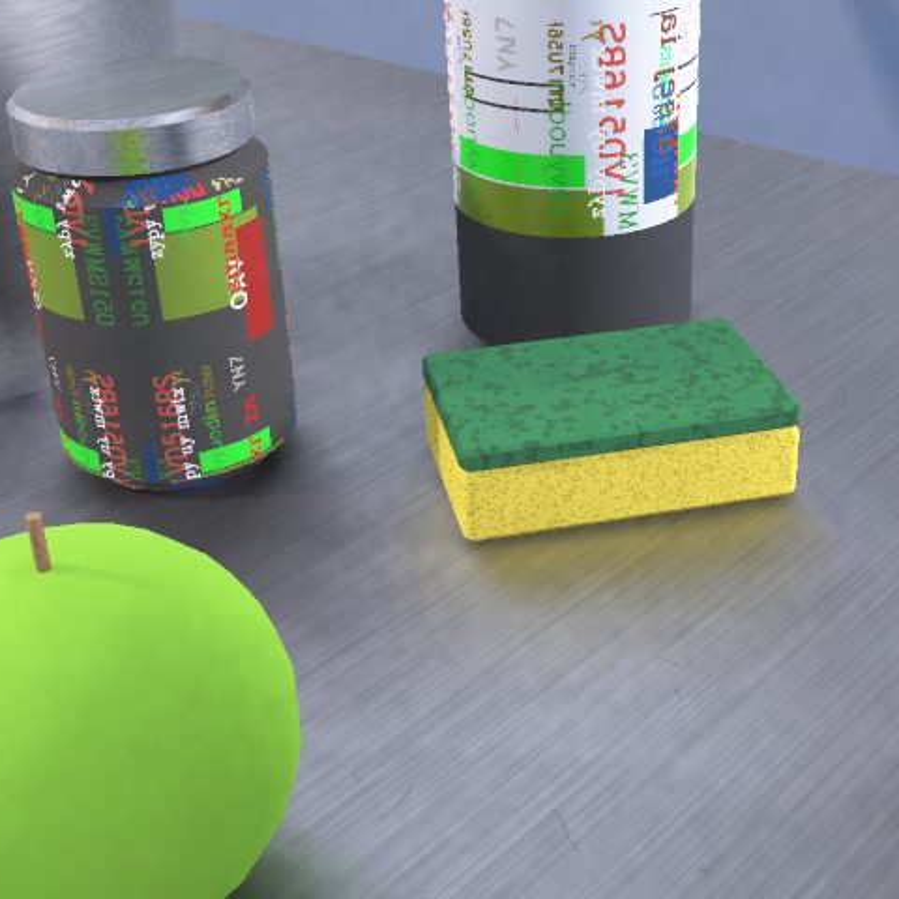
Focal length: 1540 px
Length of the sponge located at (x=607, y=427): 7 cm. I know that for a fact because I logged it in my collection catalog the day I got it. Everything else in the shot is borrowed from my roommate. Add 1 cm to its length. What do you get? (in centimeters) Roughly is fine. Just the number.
8
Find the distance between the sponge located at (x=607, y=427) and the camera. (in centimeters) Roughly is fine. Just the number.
28
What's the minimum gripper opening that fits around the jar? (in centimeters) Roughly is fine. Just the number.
5
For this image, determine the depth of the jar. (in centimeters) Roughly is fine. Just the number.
27
